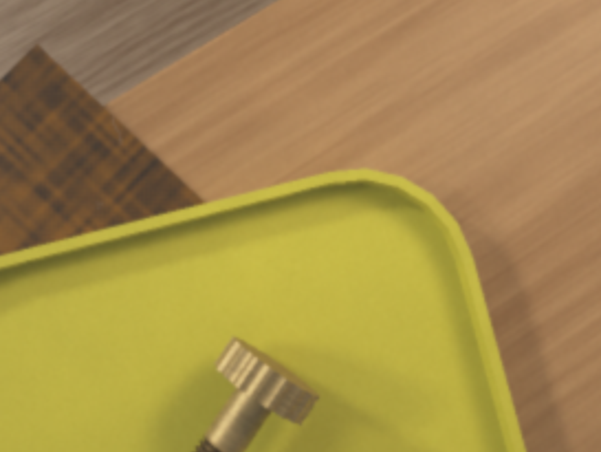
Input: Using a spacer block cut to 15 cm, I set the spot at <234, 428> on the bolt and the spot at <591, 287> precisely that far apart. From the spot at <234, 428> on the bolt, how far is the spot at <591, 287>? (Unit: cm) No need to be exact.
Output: 15
